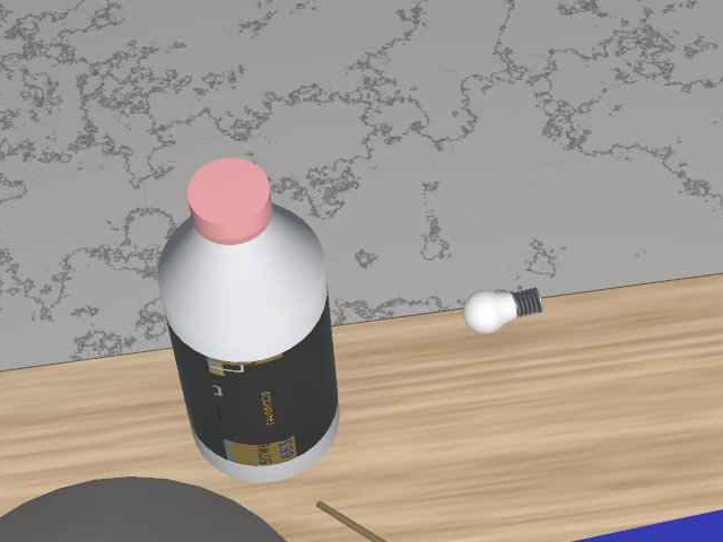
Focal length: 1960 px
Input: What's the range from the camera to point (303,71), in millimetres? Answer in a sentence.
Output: The depth of point (303,71) is 1821 mm.
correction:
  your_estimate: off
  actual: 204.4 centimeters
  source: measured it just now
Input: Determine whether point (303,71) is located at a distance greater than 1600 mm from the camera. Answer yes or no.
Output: Yes.
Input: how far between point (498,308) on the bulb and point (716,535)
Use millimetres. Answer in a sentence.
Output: The direct distance between point (498,308) on the bulb and point (716,535) works out to 331 mm.
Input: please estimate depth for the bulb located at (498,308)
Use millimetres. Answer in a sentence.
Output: The camera sees the bulb located at (498,308) at a depth of 960 mm.
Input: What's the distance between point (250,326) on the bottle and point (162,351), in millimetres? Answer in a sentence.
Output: The straight-line distance between point (250,326) on the bottle and point (162,351) is 163 mm.
